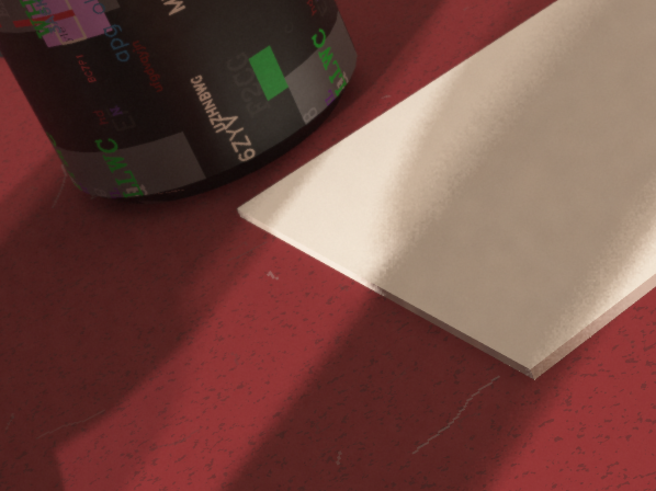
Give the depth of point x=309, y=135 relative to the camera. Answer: ~354 mm
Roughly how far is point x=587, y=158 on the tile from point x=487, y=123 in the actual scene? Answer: ~35 mm
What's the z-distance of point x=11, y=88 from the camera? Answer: ~468 mm
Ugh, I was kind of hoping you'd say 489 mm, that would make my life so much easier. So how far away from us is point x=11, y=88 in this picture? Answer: ~468 mm
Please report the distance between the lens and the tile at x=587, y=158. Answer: ~289 mm
